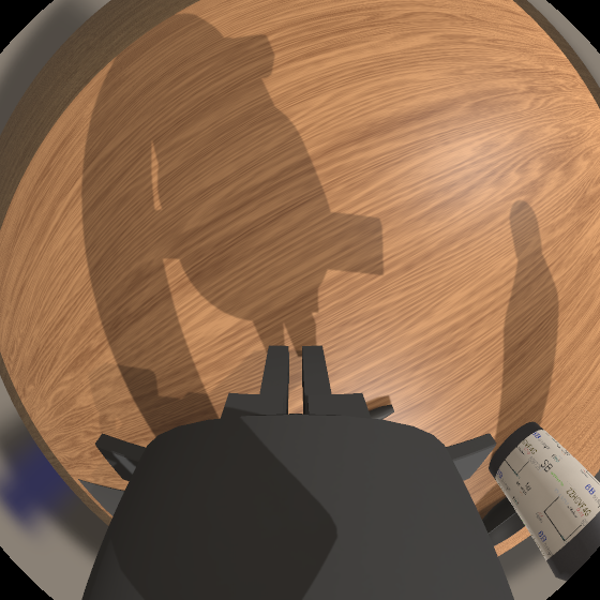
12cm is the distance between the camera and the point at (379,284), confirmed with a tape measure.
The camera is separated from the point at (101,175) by 12cm.
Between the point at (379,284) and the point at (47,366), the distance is 34cm.
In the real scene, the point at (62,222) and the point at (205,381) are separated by 19cm, point to point.
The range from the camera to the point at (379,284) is 12cm.
